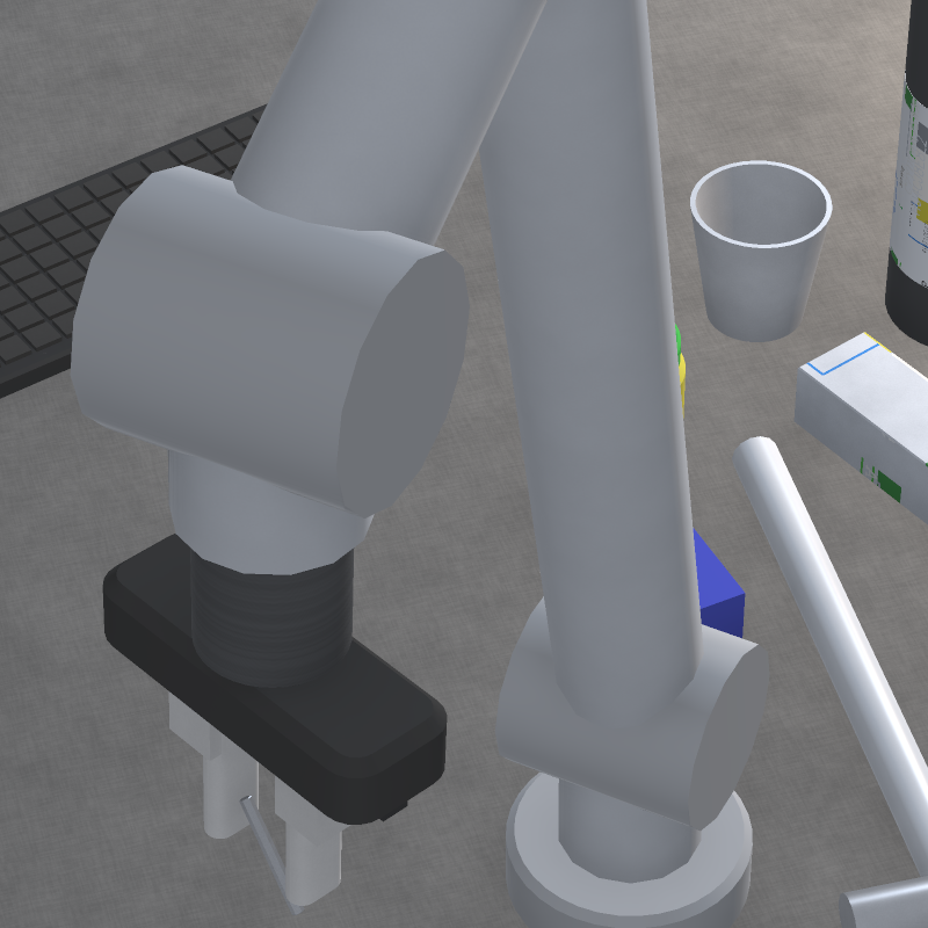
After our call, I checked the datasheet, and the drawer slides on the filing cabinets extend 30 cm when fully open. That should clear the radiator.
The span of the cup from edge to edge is 7 cm.
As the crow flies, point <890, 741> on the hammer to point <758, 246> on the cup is 33 cm.
